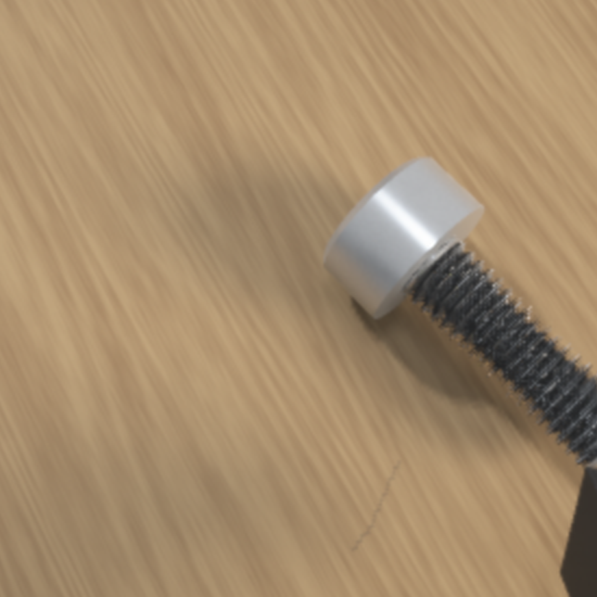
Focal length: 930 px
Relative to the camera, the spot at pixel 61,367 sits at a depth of 7.5 in.
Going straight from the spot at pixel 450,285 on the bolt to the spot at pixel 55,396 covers 3.2 in.
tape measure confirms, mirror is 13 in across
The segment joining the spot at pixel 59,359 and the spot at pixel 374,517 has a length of 2.8 in.
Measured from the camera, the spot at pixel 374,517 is 7.2 in away.
